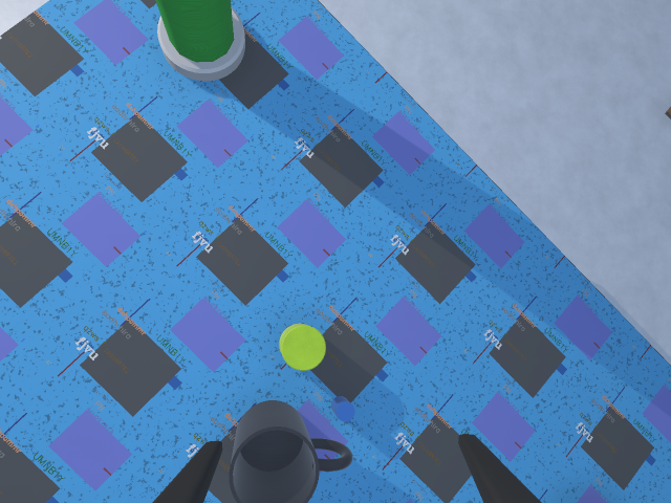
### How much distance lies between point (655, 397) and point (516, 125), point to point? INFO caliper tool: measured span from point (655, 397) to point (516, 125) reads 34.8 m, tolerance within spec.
That 34.8 m doesn't fit this picture. I'd estimate 34.8 in.

